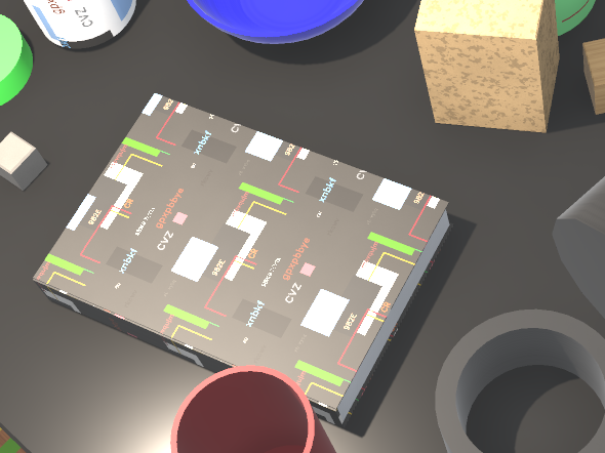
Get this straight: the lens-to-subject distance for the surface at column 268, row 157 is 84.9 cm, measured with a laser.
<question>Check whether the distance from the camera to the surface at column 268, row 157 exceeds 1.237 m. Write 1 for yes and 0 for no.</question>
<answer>0</answer>
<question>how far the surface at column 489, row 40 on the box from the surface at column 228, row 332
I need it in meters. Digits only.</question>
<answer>0.213</answer>
